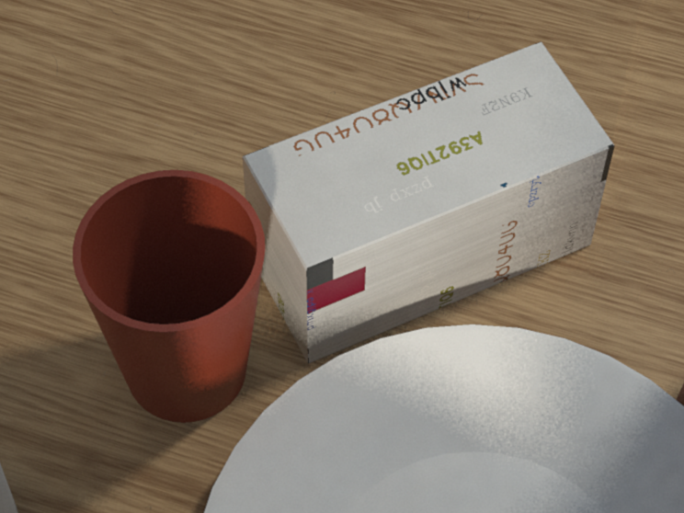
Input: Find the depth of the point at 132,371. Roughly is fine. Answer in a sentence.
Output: Seen from the camera, the point at 132,371 lies at a depth of 26 inches.
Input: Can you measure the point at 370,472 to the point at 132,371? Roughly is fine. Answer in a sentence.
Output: The point at 370,472 and the point at 132,371 are 4 inches apart.
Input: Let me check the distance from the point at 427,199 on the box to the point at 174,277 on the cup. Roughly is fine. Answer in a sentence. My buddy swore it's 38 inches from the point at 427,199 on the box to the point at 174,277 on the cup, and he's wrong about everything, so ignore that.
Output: A string stretched from the point at 427,199 on the box to the point at 174,277 on the cup would measure 4 inches.
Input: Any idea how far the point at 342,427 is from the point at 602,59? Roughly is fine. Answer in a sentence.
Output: The Euclidean distance from the point at 342,427 to the point at 602,59 measures 9 inches.
